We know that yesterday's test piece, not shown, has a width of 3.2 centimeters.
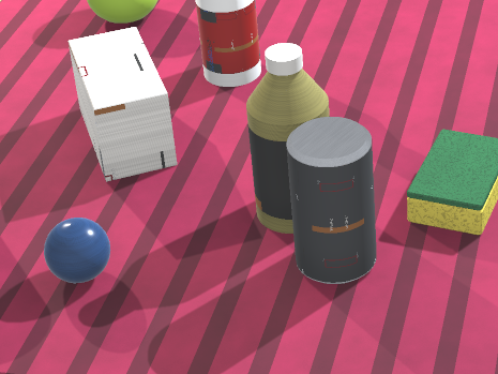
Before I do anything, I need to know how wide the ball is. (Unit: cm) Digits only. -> 5.1
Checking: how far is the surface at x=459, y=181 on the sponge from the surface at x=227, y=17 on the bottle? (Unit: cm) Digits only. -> 30.5
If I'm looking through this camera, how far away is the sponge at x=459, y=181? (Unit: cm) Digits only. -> 112.3
